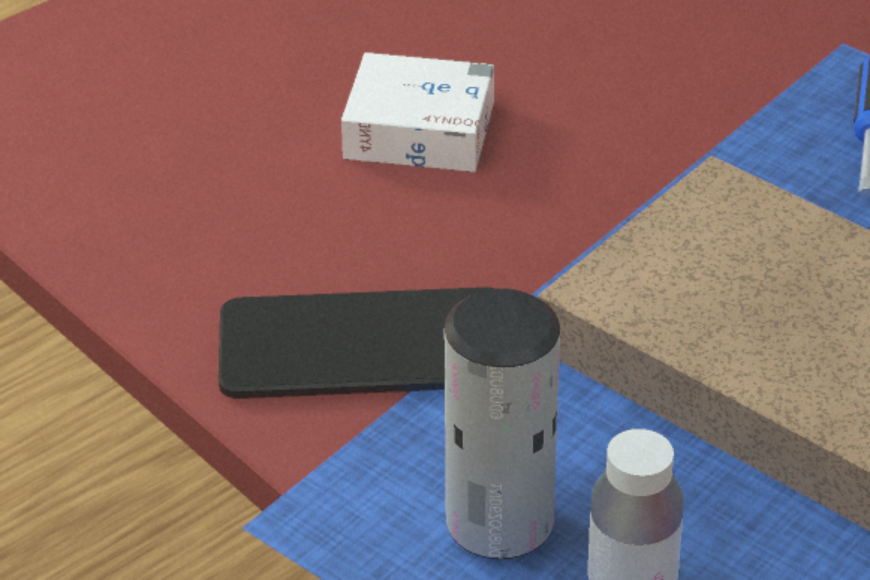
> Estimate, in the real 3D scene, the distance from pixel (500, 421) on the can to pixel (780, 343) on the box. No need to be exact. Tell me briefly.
0.19m
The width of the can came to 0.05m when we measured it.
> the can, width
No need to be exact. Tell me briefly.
0.05m wide.
